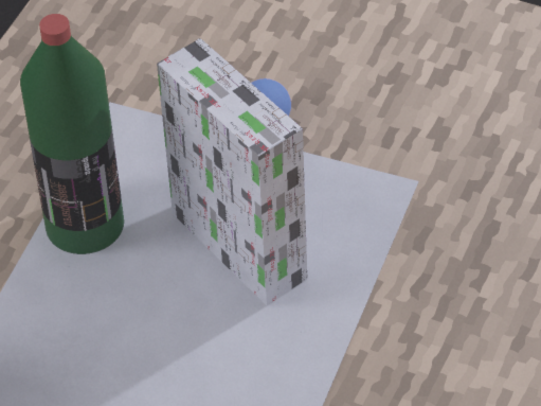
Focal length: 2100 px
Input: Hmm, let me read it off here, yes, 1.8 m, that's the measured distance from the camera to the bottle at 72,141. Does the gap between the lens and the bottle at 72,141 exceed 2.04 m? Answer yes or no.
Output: no
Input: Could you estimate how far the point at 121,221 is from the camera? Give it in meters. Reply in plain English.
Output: The range from the camera to the point at 121,221 is 1.92 m.
